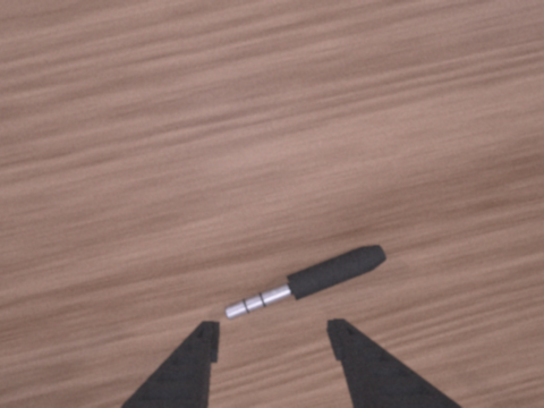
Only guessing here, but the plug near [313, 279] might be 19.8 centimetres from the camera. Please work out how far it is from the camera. 15.5 centimetres.
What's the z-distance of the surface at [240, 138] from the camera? 14.6 centimetres.
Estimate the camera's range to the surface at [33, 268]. 14.7 centimetres.
